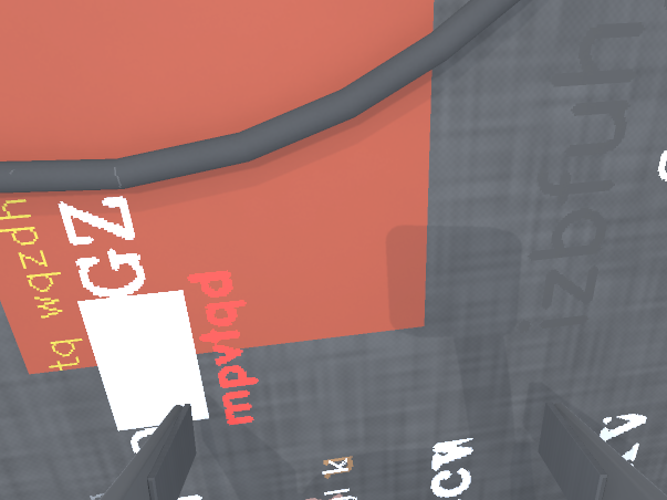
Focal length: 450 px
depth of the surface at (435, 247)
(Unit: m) About 0.125 m
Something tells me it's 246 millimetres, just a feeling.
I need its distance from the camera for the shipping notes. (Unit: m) About 0.125 m
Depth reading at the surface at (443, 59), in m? About 0.101 m
